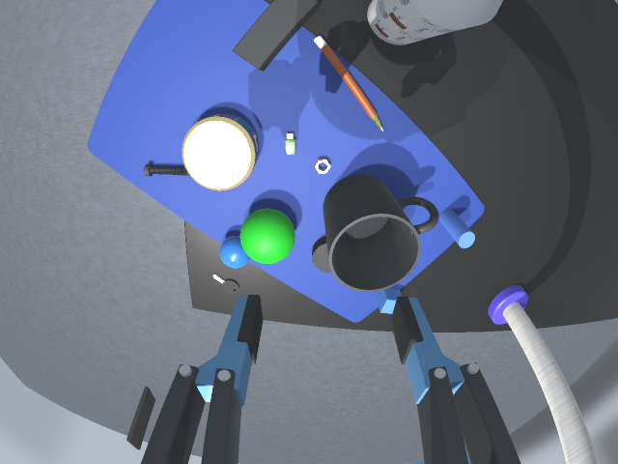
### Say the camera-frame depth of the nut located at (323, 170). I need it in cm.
32.5 centimetres.

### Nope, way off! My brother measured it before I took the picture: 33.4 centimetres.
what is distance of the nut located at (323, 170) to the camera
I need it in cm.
33.4 centimetres.

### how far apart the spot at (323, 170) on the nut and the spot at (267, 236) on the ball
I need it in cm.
10.3 centimetres.

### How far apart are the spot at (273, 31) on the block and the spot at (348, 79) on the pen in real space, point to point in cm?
9.7 centimetres.

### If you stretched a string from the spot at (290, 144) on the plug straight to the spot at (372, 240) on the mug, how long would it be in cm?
16.5 centimetres.

